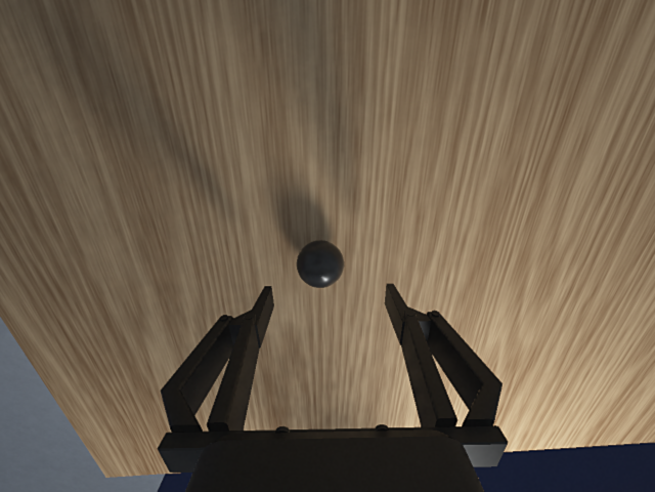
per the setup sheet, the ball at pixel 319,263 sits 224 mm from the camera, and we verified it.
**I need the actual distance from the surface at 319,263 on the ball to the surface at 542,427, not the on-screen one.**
Approx. 544 mm.

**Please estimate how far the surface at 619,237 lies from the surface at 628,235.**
Approx. 11 mm.

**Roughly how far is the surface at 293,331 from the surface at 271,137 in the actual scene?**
Approx. 234 mm.

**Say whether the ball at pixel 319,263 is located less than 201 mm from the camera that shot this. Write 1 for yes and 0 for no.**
0

